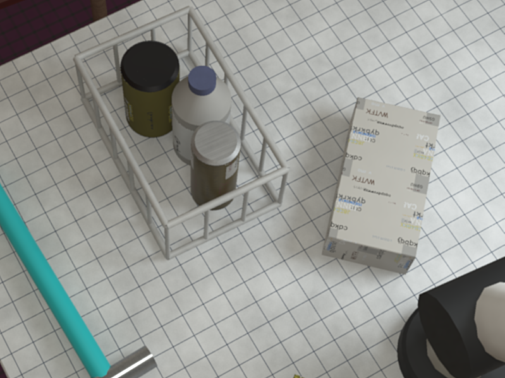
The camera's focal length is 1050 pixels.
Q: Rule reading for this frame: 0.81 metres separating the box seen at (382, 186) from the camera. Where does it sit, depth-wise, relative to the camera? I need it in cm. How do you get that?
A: Distance from the camera ~ 81.0 cm (from the question)
Answer: 81.0 cm
